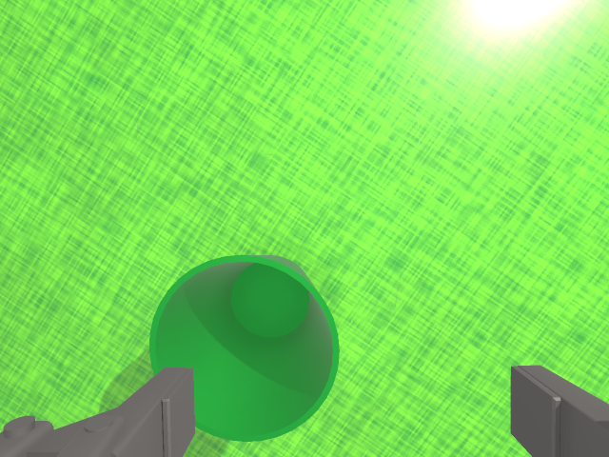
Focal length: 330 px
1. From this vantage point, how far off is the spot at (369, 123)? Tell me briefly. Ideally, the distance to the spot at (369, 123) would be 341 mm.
The depth is 234 mm.
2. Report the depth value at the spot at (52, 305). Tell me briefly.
253 mm or so.
